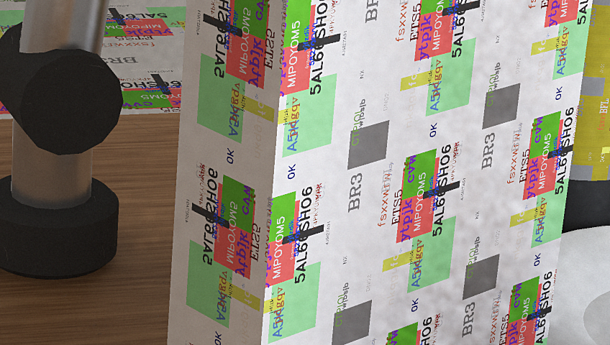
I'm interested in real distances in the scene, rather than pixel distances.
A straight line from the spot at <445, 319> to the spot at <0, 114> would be 261.7 cm long.
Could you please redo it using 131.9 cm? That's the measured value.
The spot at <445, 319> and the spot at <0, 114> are 131.9 cm apart.
